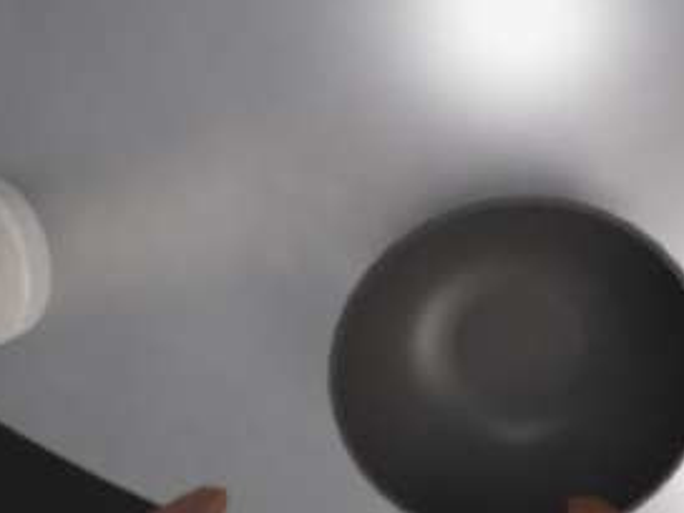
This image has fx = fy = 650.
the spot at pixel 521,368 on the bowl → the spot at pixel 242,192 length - 14.3 centimetres.
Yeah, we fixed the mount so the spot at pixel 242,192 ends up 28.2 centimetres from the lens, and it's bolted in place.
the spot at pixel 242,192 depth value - 28.2 centimetres.
